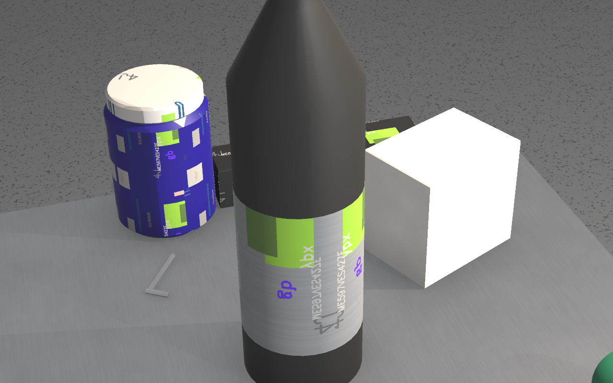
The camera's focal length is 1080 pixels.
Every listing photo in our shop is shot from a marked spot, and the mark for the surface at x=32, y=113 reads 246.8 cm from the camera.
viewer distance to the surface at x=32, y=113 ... 246.8 cm
